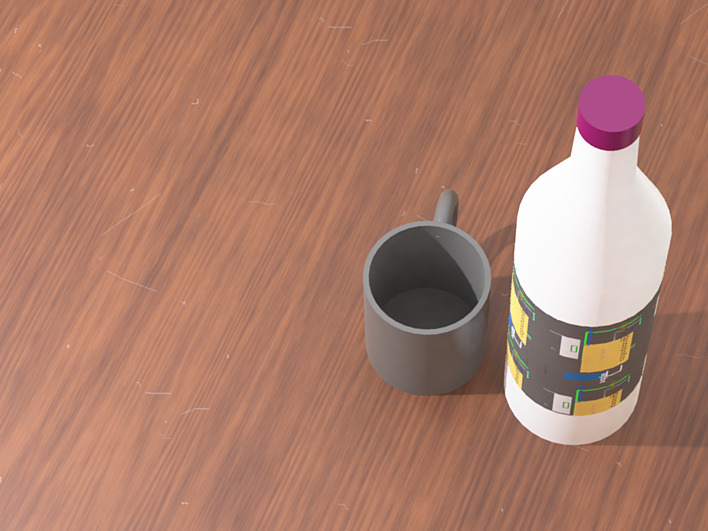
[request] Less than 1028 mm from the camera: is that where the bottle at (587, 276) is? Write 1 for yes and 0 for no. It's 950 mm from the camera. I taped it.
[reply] 1
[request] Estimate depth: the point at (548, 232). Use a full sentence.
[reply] The range from the camera to the point at (548, 232) is 948 mm.
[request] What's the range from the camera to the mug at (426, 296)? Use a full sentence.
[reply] Seen from the camera, the mug at (426, 296) lies at a depth of 1126 mm.
